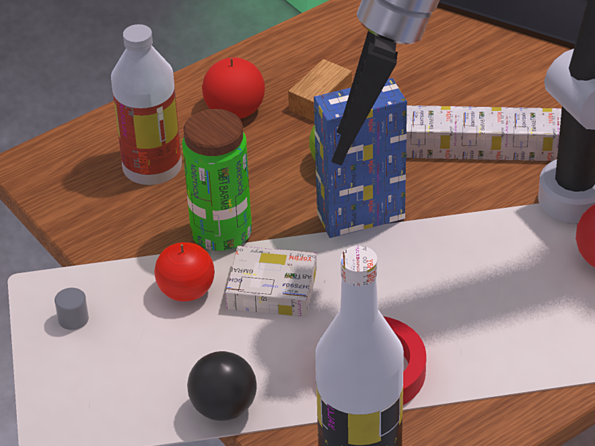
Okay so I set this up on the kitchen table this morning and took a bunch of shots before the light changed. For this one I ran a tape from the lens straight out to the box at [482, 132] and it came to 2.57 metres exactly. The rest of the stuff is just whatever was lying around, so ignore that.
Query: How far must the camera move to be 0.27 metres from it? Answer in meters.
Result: That comes to 2.3 metres.
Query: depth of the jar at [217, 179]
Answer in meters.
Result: That's 2.38 metres.
